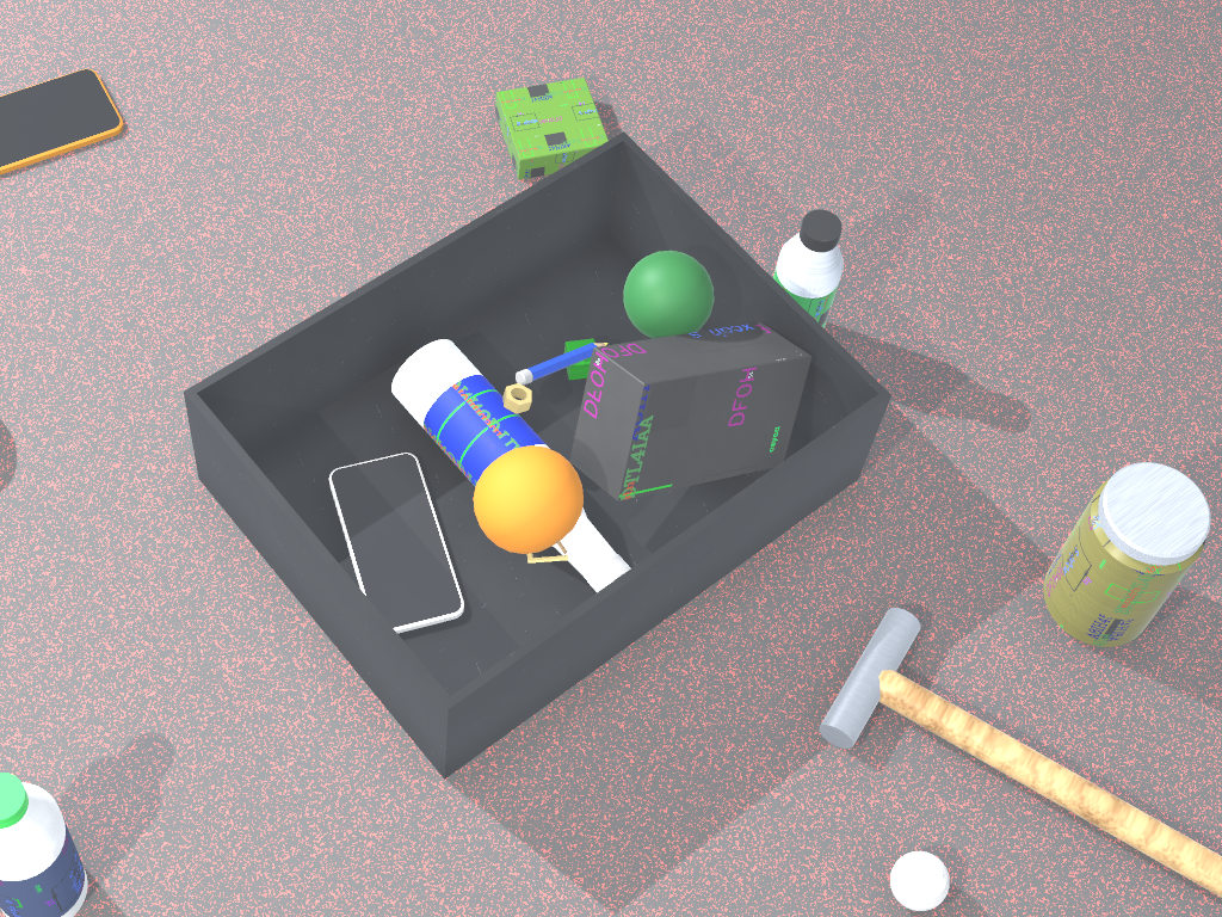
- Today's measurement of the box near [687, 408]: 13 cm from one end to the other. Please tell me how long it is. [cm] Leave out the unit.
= 13
